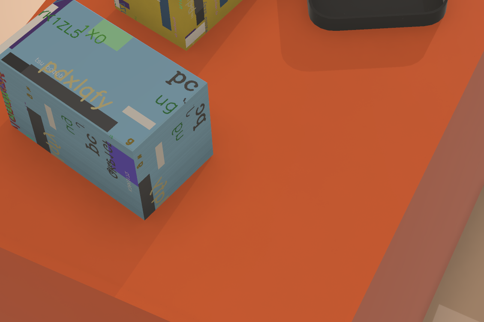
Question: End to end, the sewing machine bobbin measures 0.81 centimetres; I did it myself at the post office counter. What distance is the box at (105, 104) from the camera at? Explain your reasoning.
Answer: Actual span ≈ 14.8 cm
Edges: (13, 35), (198, 167)
Apparent span = √((198 − 13)² + (167 − 35)²) = 227 px
Focal length ≈ 1130 px
Depth = focal length × actual span / apparent span = 1130 × 14.8 / 227 = 73.7 cm
